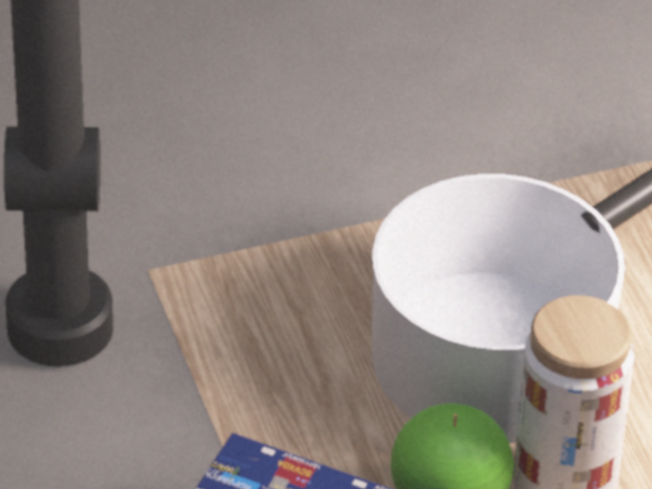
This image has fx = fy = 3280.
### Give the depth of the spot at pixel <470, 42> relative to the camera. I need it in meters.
About 2.53 m.

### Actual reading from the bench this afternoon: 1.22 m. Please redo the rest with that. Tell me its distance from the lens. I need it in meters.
1.22 m.

